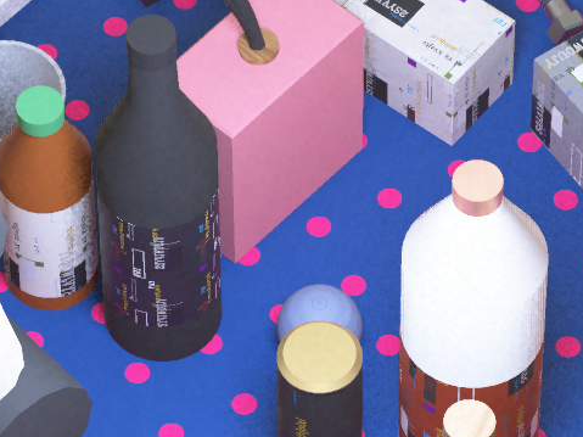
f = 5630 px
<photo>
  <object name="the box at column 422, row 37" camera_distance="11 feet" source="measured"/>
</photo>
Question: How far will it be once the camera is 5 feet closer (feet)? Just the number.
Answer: 6

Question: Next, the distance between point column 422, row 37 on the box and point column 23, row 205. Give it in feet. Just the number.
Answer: 1

